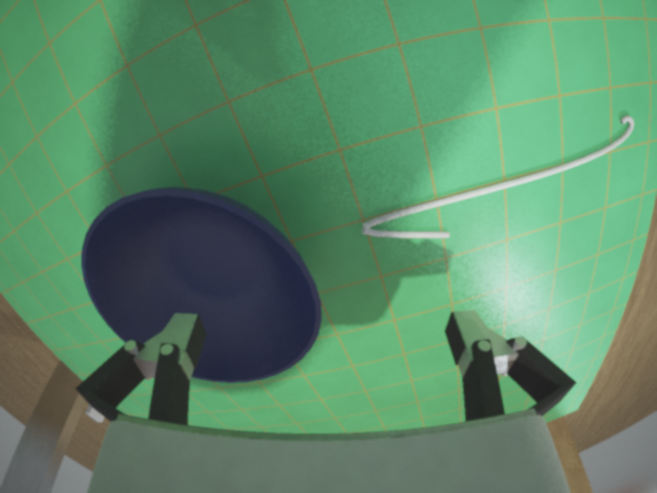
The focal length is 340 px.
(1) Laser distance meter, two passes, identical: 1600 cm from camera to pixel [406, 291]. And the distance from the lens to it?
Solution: 1600 cm can't be right. It looks like about 21.8 cm.
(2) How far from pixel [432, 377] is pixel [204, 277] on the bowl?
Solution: 21.2 cm.
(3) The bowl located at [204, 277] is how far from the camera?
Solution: 20.5 cm.
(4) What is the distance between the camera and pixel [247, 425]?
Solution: 33.1 cm.
